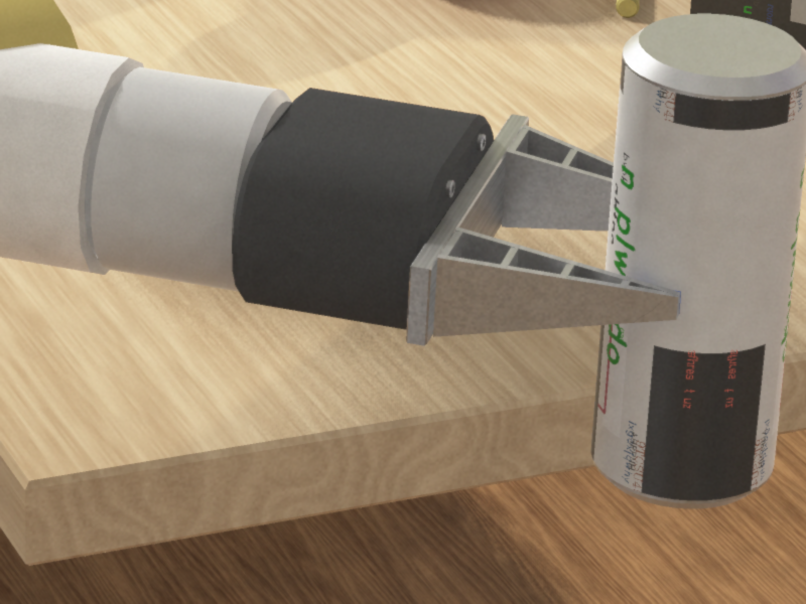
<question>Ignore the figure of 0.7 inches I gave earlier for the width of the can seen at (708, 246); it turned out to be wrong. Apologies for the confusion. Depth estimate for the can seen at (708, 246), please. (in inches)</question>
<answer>41.1</answer>
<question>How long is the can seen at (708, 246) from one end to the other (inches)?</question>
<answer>5.5</answer>
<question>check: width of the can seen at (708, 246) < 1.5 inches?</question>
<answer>Nope</answer>
